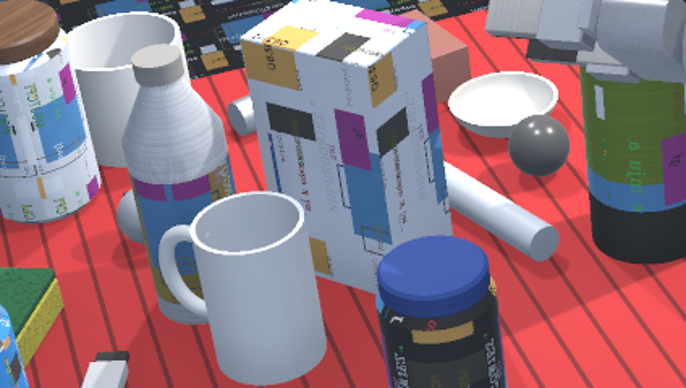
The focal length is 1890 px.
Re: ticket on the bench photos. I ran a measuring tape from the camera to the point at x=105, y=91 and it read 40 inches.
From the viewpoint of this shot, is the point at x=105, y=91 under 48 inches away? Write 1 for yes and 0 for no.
1
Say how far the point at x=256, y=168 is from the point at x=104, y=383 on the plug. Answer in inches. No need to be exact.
It comes to 8 inches.
